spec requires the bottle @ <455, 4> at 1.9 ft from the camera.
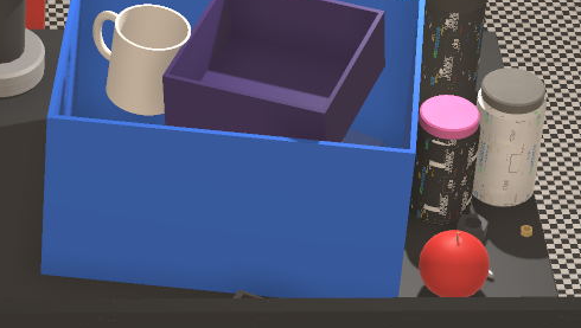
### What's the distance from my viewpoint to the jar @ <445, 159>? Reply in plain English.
Seen from the camera, the jar @ <445, 159> lies at a depth of 13.2 ft.

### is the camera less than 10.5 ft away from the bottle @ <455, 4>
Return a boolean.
false

